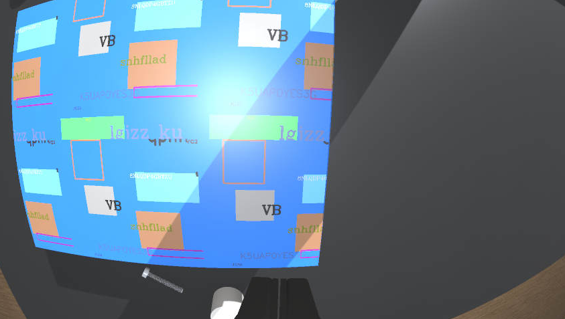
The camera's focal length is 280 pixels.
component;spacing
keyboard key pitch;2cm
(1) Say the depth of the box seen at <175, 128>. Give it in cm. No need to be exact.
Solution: The box seen at <175, 128> is at a depth of 14cm.
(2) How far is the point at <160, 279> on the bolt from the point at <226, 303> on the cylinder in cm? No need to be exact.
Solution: Straight-line distance, the point at <160, 279> on the bolt to the point at <226, 303> on the cylinder: 7cm.
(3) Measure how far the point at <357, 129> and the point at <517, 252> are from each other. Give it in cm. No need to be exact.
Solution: The distance from the point at <357, 129> to the point at <517, 252> is 38cm.
